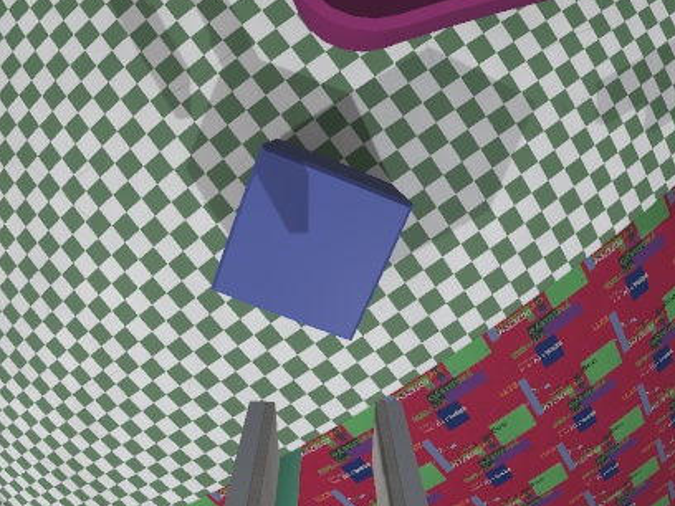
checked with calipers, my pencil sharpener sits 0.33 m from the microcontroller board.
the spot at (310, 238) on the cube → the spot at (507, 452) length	1.411 m
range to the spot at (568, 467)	1.328 m
